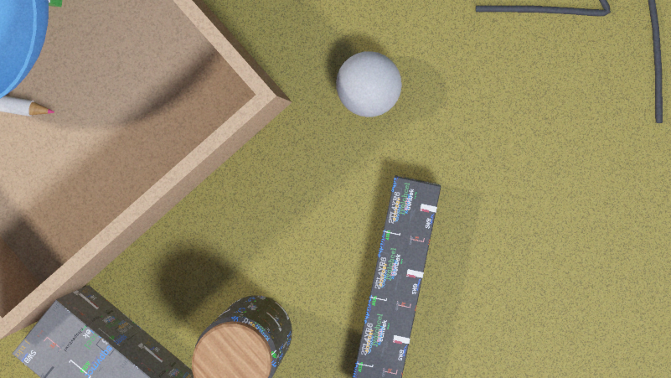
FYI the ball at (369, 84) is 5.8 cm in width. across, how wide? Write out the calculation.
True span ≈ 5.8 cm (given)
There's nothing to calculate: the width is 5.8 cm.
